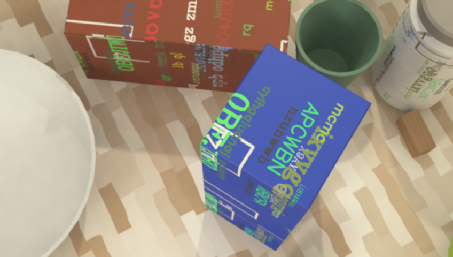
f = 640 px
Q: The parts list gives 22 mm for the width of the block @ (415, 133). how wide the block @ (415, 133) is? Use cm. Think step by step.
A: True span = 2.2 cm (given)
There's nothing to calculate: the width is 2.2 cm.
